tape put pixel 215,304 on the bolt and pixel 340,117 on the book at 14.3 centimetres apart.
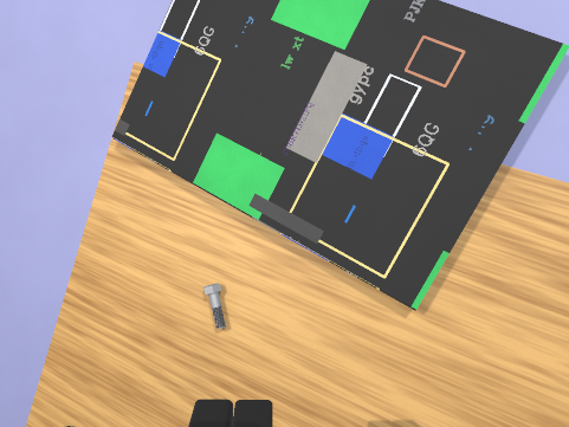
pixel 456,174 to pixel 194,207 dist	16.8 centimetres
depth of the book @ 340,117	24.1 centimetres
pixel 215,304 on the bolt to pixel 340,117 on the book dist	14.3 centimetres
